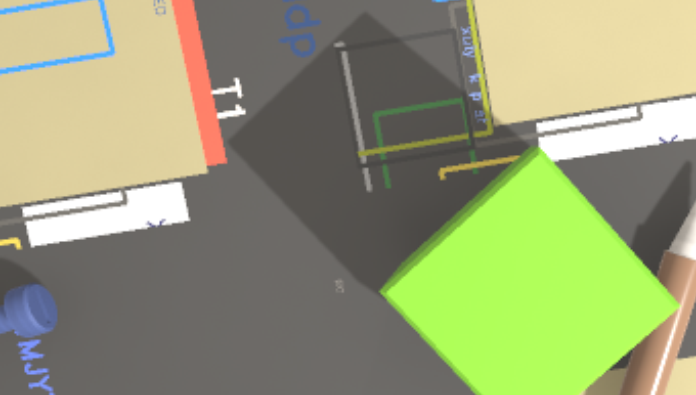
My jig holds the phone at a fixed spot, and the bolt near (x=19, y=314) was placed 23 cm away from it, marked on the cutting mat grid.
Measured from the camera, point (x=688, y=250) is 20 cm away.
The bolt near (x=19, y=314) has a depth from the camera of 23 cm.
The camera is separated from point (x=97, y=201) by 24 cm.
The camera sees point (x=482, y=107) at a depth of 22 cm.
